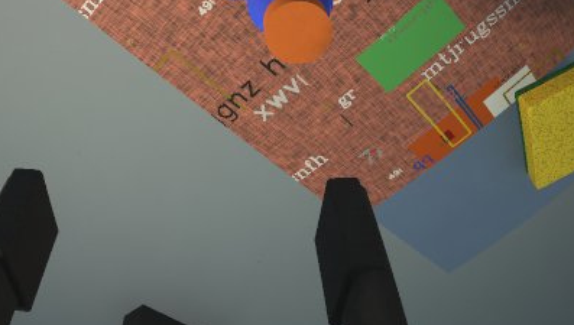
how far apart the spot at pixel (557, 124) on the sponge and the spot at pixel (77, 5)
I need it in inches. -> 16 inches
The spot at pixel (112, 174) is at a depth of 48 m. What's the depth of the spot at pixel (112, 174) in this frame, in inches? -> I think there's been a mix-up: it looks like 48 inches, not 48 m.
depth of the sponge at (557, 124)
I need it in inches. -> 15 inches
